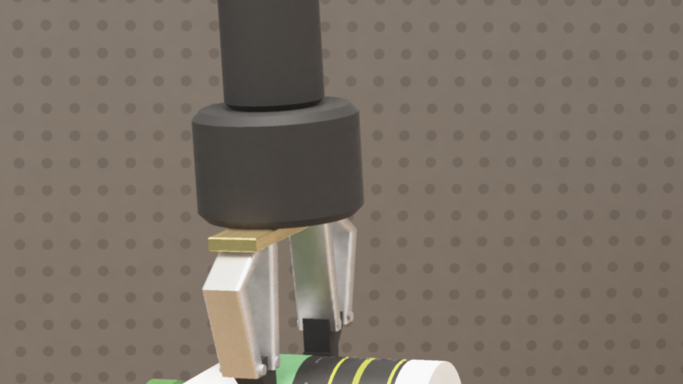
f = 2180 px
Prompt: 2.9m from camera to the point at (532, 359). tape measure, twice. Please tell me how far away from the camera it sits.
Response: 2.9m

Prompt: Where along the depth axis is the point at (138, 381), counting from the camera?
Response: roughly 2.84m

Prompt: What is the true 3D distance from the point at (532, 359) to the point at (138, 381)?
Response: roughly 0.52m

